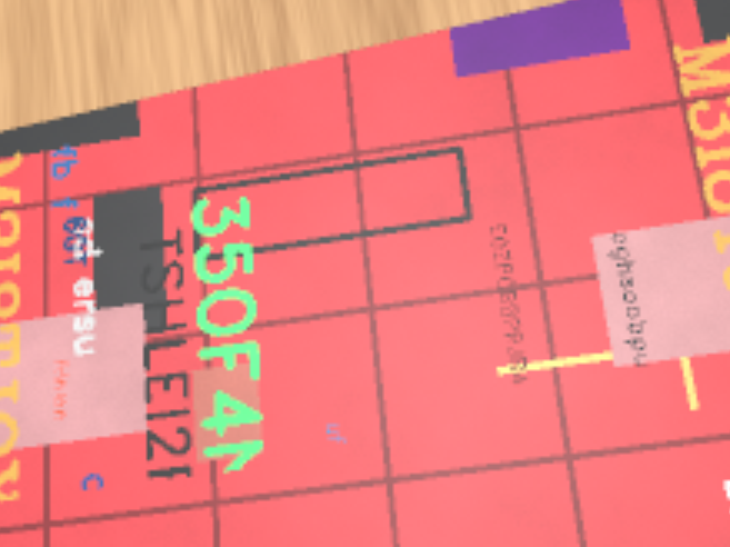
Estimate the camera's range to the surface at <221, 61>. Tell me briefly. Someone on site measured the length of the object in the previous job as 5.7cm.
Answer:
The surface at <221, 61> is at a depth of 45.9cm.
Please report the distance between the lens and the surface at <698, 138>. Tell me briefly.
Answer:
The camera sees the surface at <698, 138> at a depth of 42.2cm.
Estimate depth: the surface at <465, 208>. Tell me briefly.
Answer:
The surface at <465, 208> sits 42.8cm from the camera.
